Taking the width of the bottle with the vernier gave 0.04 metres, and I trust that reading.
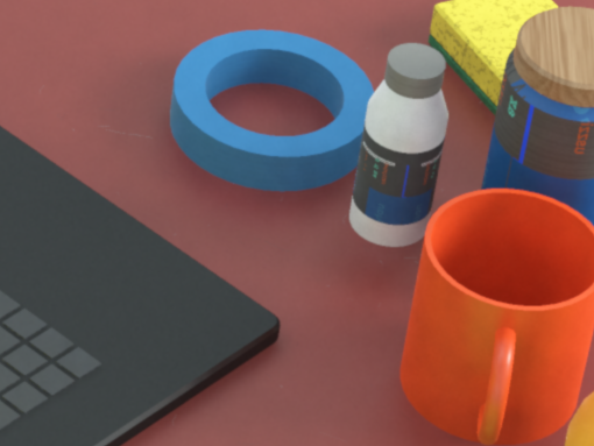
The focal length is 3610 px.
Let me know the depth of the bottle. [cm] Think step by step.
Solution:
True size ≈ 4.0 cm, as given
Opposite edges: (363, 137), (442, 151)
Apparent size = √((442 − 363)² + (151 − 137)²) = 80 px
Depth = focal length × true size / apparent size = 3610 × 4.0 / 80 = 180.5 cm
